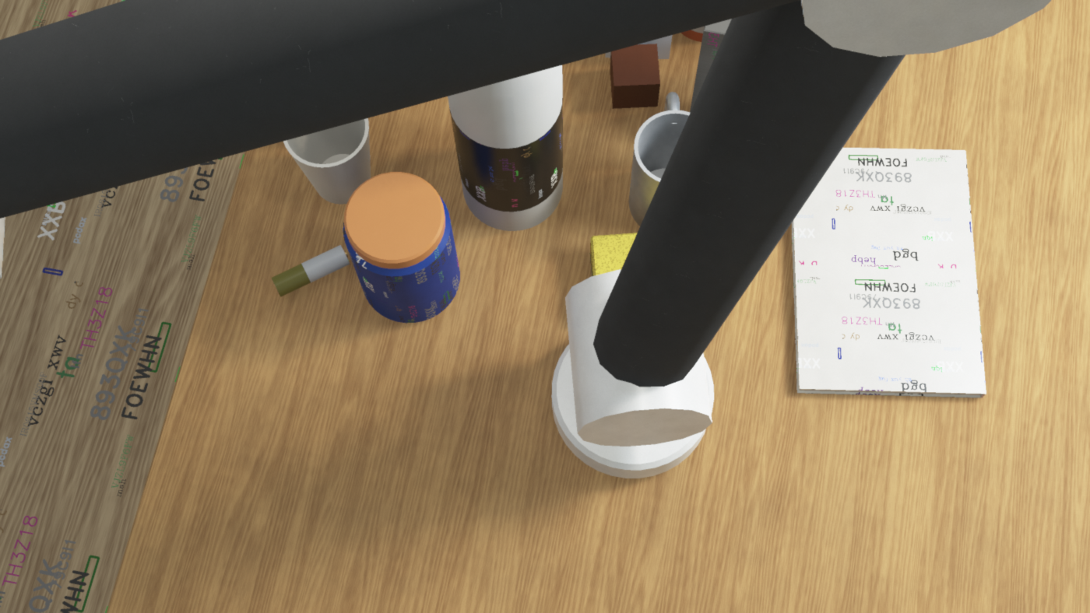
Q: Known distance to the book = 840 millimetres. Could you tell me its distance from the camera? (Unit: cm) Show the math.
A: Distance from the camera = 84.0 cm (given)
No estimate is needed, so the answer is 84.0 cm.
